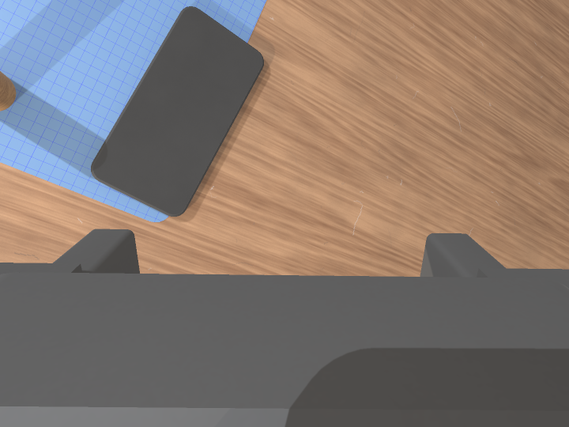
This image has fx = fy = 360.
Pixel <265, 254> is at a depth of 33 centimeters.
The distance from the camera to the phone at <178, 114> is 29.1 centimeters.
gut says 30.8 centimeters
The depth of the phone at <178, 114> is 29.1 centimeters.
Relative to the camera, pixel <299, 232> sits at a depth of 34 centimeters.
